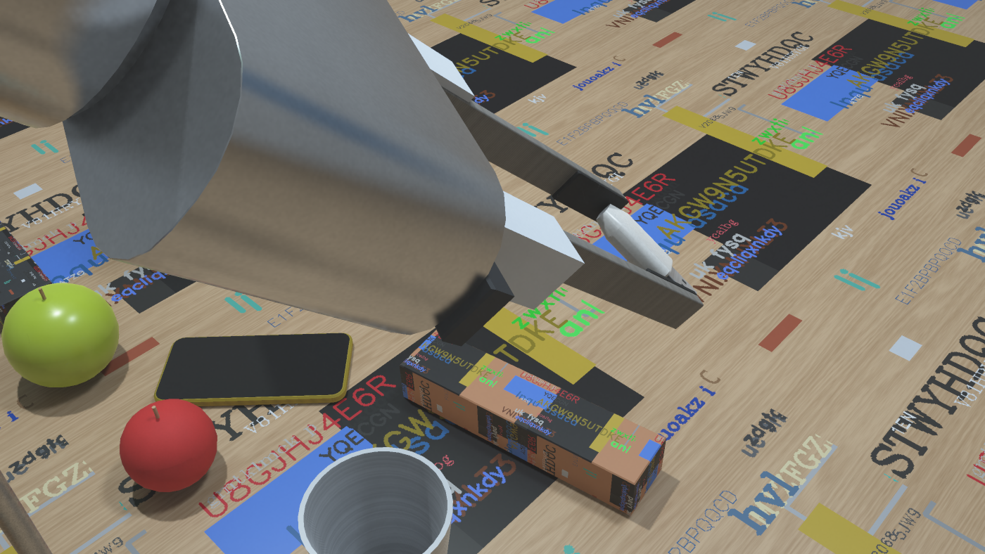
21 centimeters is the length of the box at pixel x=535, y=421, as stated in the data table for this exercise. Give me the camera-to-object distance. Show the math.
Physical size = 21.0 cm (given)
Edges: (409, 357), (654, 479)
Size in the image = √((654 − 409)² + (479 − 357)²) = 274 px
Focal length ≈ 890 px
Distance from the camera = focal length × physical size / size in the image = 890 × 21.0 / 274 = 68.2 cm
